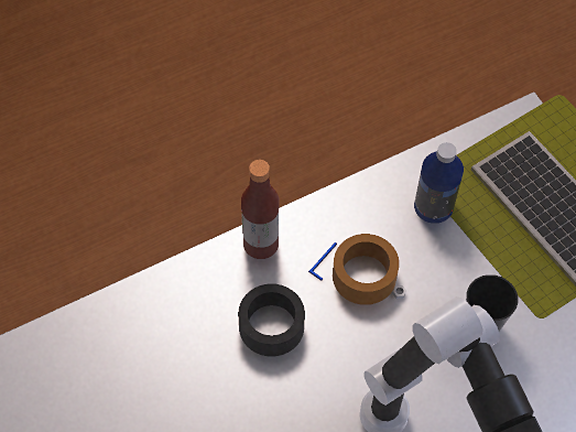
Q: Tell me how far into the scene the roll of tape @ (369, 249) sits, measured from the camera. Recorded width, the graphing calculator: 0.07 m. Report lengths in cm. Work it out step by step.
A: Actual span: about 10.5 cm
Endpoints: (333, 264), (397, 273)
Span in the image = sqrt((397 - 333)^2 + (273 - 264)^2) = 65 px
Focal length: about 1170 px
Depth = focal length * actual span / span in the image = 1170 * 10.5 / 65 = 189.0 cm
